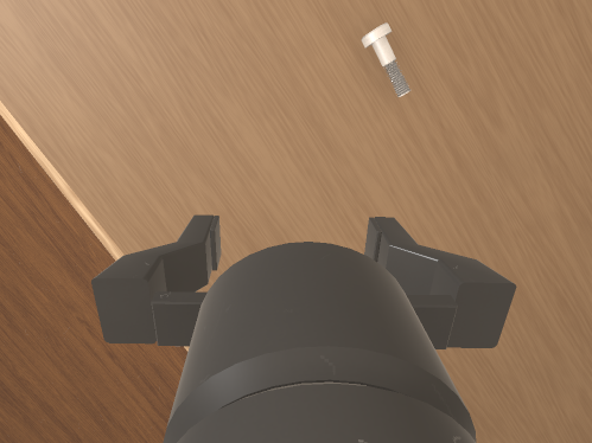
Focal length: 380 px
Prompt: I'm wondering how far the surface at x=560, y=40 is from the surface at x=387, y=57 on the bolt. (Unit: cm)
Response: Approx. 8.9 centimeters

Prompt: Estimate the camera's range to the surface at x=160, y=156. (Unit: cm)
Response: Approx. 24.2 centimeters

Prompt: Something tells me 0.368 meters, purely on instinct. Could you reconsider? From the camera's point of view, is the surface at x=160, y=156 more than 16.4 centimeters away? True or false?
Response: True

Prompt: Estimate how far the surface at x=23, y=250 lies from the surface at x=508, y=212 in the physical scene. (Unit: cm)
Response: Approx. 122.9 centimeters

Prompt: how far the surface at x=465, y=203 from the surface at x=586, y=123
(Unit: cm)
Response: Approx. 7.2 centimeters

